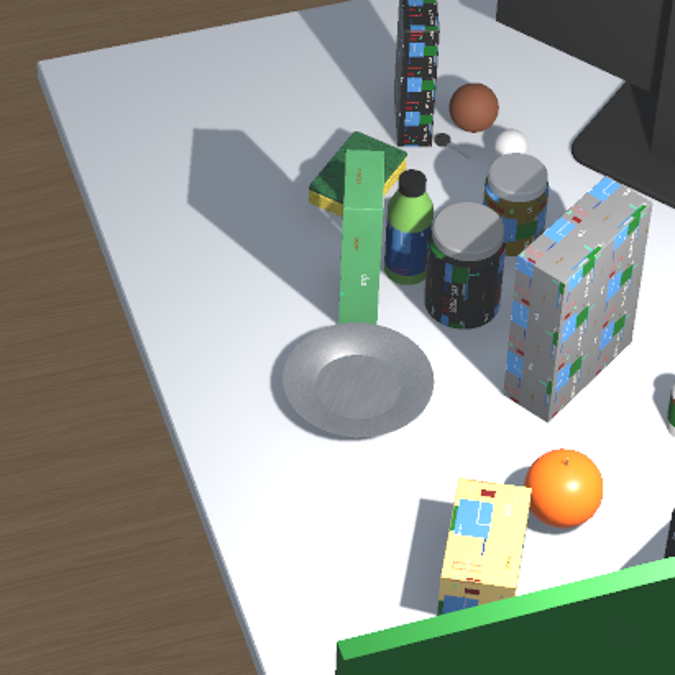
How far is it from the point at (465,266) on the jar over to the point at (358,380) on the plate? The distance is about 0.16 meters.
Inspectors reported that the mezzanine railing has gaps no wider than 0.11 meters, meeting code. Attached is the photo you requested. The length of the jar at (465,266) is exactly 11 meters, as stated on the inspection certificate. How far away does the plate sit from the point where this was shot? It's about 3.1 meters away.
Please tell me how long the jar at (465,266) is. Roughly 0.14 meters. The 11 meters figure must have the wrong number or unit.
